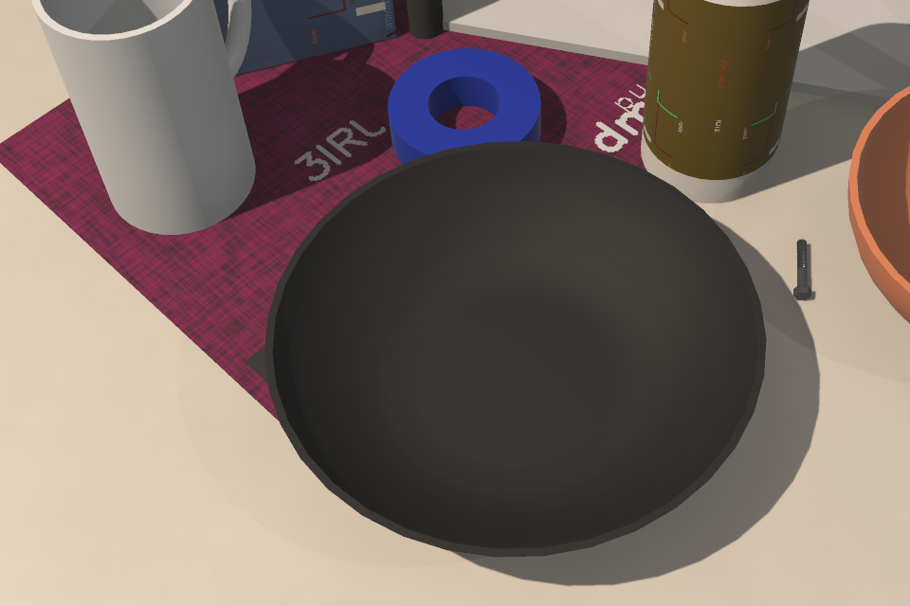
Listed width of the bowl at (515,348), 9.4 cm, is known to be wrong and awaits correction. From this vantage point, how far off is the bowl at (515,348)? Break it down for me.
Actual size ~ 18.3 cm
Opposite edges: (264, 348), (765, 348)
Size in pixels = 765 - 264 = 501 px
Focal length ~ 1370 px
Depth = focal length * actual size / size in pixels = 1370 * 18.3 / 501 = 50.0 cm
